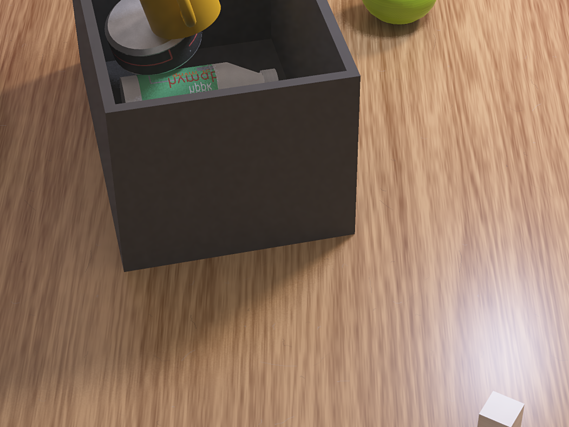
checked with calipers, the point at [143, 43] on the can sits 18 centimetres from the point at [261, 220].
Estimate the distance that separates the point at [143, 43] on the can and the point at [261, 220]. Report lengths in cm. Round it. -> Between the point at [143, 43] on the can and the point at [261, 220], the distance is 18 centimetres.
